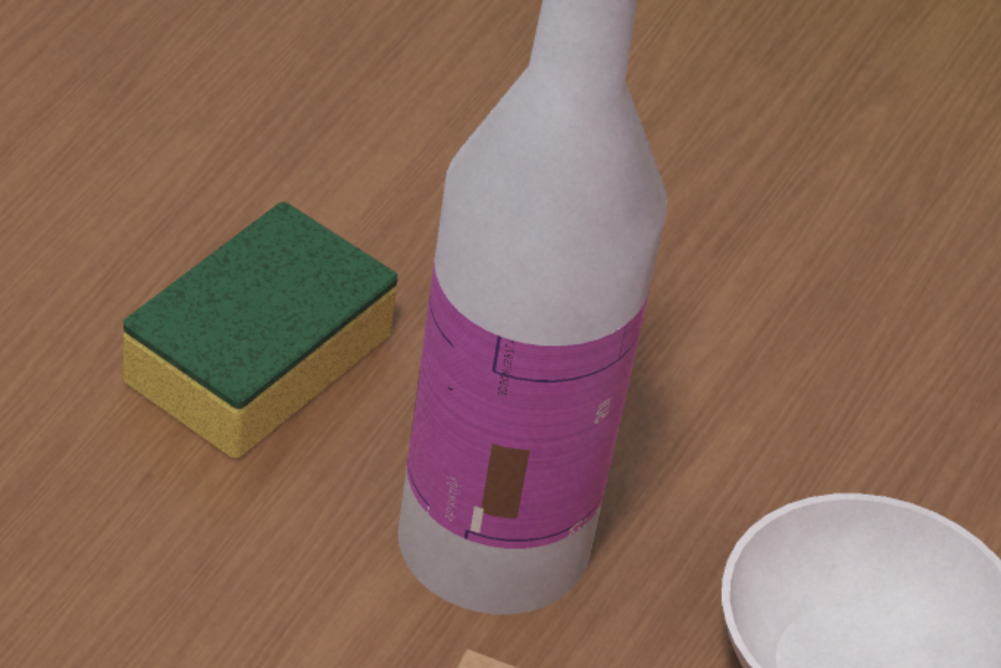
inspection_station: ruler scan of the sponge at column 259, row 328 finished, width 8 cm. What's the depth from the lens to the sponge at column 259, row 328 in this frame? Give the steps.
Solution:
Actual span ≈ 8.0 cm (given)
Edges: (205, 259), (315, 395)
Span in pixels = √((315 − 205)² + (395 − 259)²) = 175 px
Focal length ≈ 2720 px
Depth = focal length × actual span ÷ span in pixels = 2720 × 8.0 ÷ 175 = 124.3 cm
